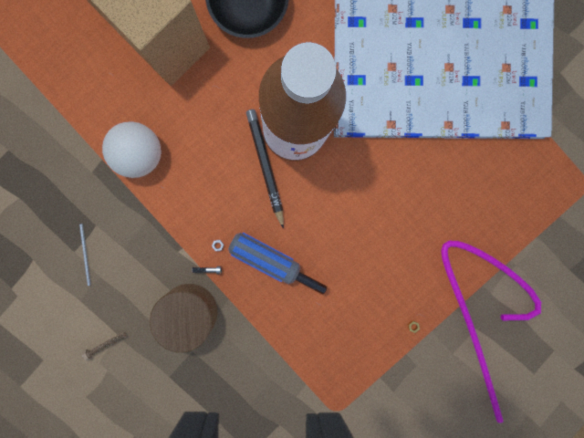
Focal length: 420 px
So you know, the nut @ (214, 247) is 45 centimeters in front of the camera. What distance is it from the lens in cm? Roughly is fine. 45 centimeters.
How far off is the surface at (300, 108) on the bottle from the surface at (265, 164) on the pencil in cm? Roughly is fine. Roughly 16 centimeters.
